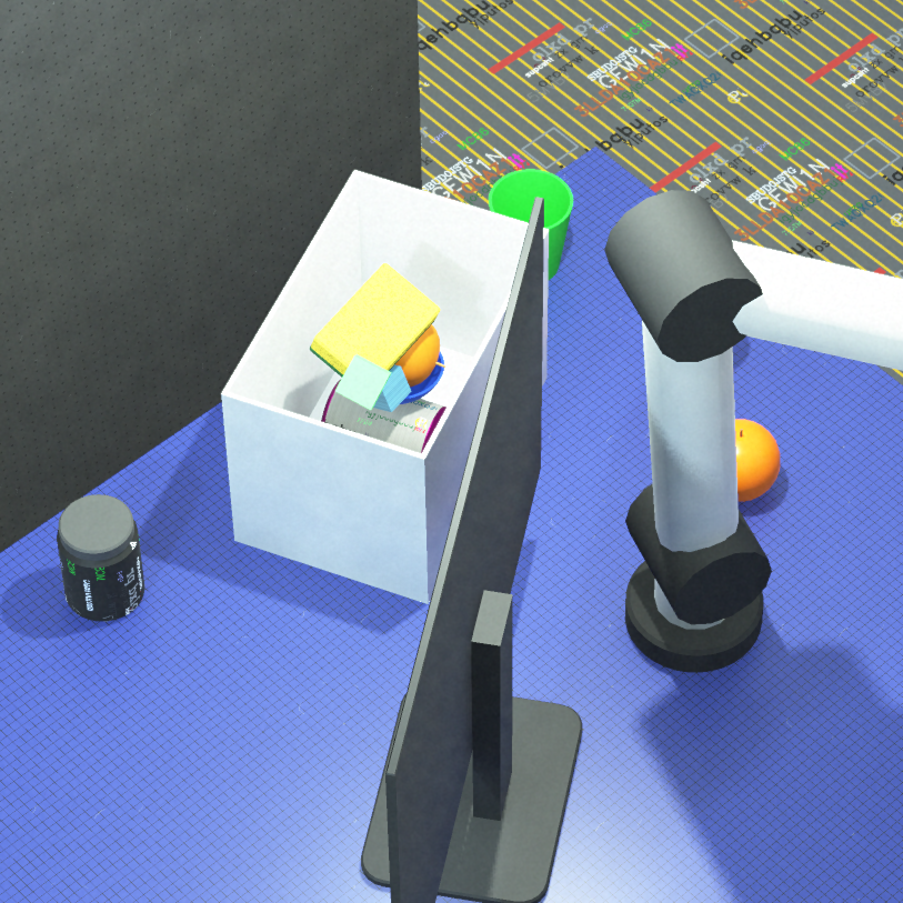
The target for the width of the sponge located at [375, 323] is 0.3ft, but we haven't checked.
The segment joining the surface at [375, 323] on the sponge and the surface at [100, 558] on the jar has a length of 1.1ft.
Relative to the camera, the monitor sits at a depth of 10.6ft.
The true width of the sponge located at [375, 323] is 0.2ft.
